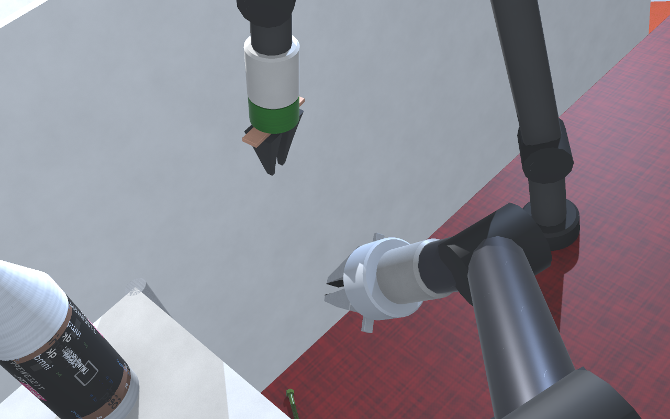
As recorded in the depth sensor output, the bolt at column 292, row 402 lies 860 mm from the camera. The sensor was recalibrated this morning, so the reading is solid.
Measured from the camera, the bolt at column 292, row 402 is 860 mm away.
